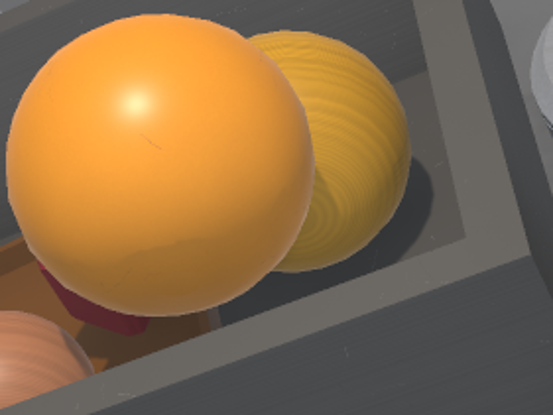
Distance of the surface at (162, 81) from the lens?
15.3 inches
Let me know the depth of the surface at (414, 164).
20.2 inches
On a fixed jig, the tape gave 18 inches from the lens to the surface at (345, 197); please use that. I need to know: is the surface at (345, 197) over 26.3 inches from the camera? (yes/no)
no
